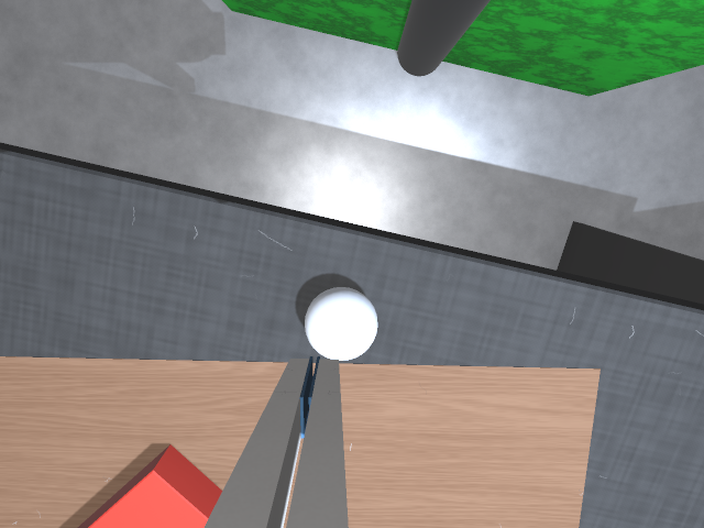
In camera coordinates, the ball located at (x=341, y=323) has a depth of 23.5 cm.
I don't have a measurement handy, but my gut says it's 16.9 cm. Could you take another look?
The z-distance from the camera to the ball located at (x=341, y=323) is 23.5 cm.
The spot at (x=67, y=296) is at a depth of 27.7 cm.
